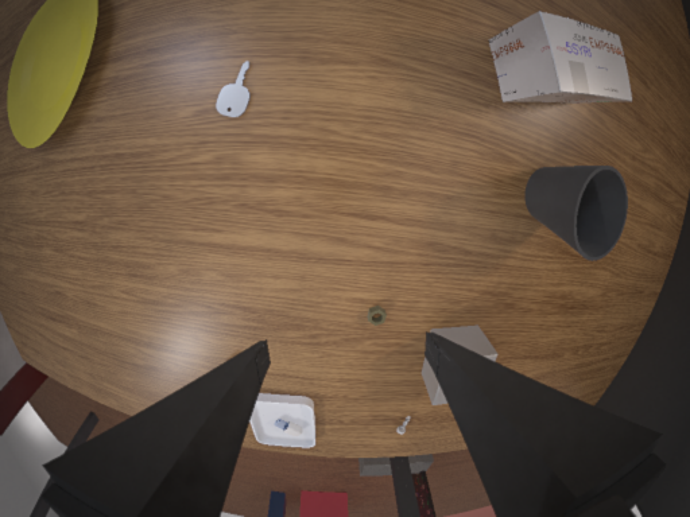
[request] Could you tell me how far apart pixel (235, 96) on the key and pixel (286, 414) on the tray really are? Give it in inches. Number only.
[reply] 14
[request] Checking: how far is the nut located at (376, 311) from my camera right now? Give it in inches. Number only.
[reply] 10.1
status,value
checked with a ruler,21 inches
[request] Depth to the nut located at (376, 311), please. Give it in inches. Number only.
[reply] 21
